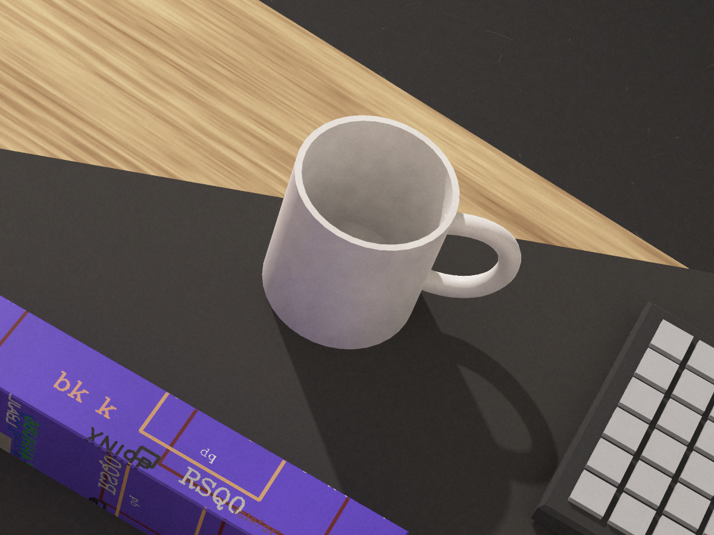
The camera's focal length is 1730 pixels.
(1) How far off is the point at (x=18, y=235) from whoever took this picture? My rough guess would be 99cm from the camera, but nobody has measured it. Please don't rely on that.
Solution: Somewhere near 76.4cm.
